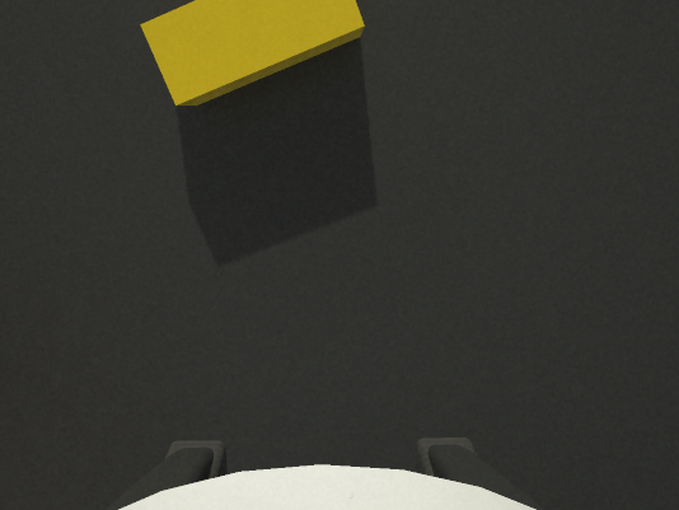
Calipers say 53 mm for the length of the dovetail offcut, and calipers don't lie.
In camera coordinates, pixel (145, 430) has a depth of 255 mm.
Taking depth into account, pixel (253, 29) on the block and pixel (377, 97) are 54 mm apart.
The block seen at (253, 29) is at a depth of 191 mm.
